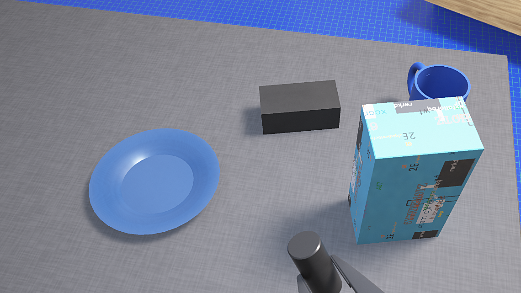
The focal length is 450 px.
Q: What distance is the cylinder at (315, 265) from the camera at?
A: roughly 36.6 cm
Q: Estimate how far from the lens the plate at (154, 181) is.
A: roughly 58.9 cm
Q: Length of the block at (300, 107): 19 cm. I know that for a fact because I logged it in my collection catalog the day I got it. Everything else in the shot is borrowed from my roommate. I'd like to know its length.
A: 19 cm
